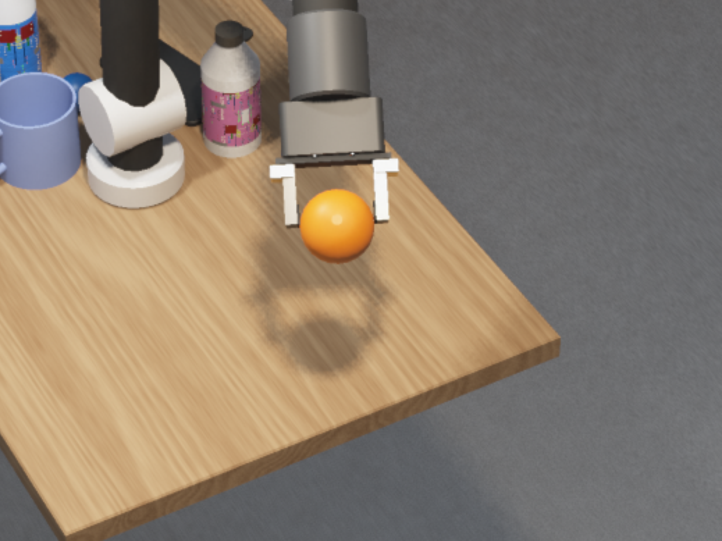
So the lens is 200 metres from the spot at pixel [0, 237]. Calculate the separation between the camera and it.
About 2.7 metres, going by the photo. Is 200 metres a typo?
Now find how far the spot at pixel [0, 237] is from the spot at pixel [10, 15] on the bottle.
0.25 metres
